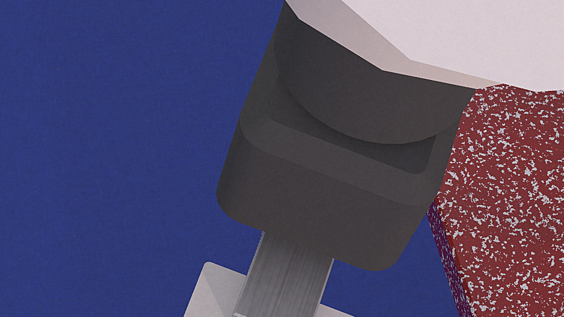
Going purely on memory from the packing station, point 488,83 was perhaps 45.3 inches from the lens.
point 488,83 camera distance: 8.9 inches.
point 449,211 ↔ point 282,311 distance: 19.1 inches.
